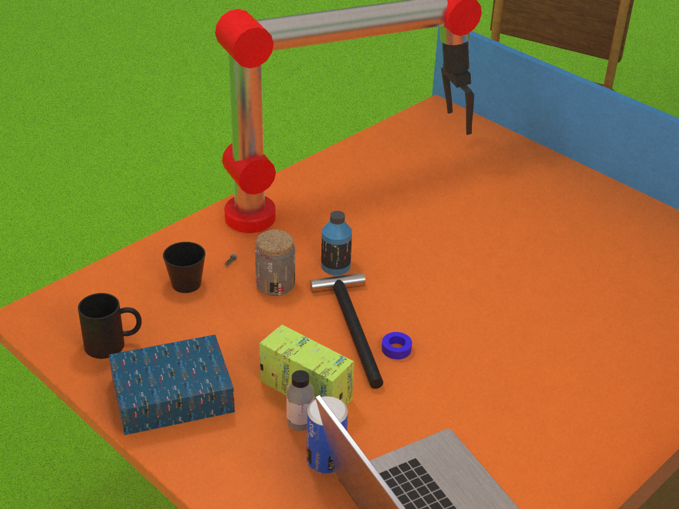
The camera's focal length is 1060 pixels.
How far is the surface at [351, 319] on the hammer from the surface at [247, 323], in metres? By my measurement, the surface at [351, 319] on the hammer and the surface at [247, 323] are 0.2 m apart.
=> 0.2 m.
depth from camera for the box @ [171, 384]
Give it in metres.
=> 1.8 m.
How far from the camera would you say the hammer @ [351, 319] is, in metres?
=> 2 m.
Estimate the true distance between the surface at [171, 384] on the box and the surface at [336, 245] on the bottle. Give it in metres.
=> 0.48 m.
